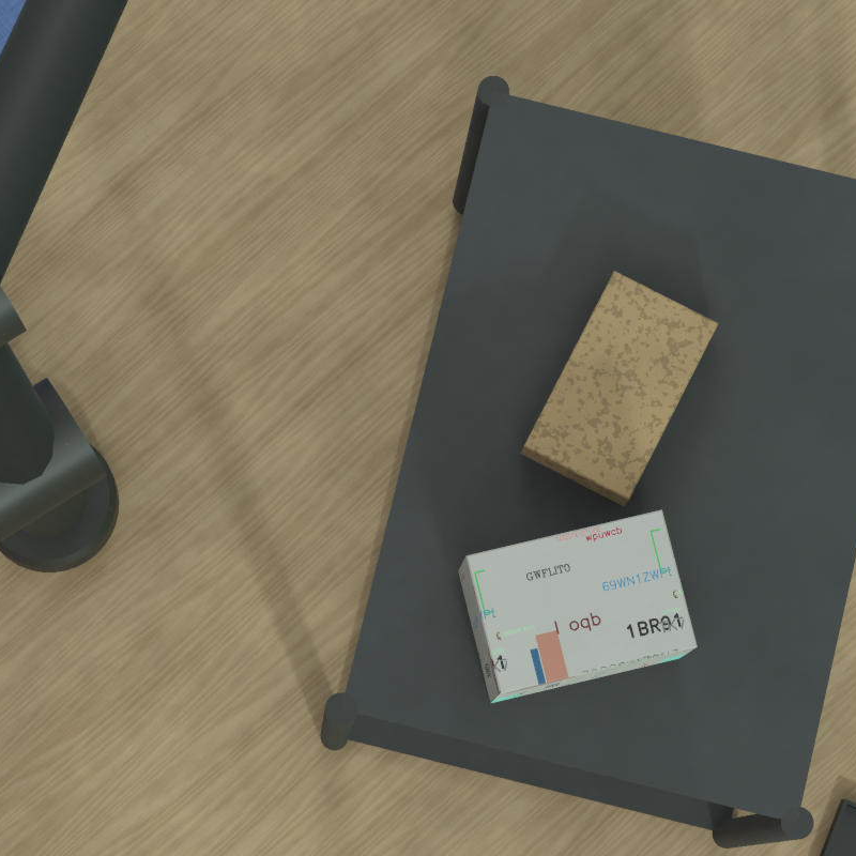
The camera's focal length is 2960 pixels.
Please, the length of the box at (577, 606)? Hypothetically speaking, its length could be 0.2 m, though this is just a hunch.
approximately 0.11 m
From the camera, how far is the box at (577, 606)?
approximately 1.48 m
